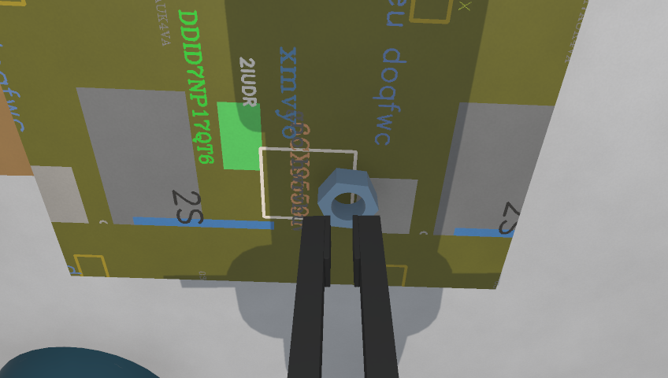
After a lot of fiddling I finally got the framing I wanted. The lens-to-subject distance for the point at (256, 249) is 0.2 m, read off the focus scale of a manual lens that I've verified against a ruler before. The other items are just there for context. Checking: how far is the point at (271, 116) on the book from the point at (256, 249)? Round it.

about 0.06 m

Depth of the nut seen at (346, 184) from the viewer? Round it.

about 0.17 m

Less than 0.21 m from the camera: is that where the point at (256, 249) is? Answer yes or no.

yes

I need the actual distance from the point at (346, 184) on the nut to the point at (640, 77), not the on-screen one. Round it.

about 0.11 m

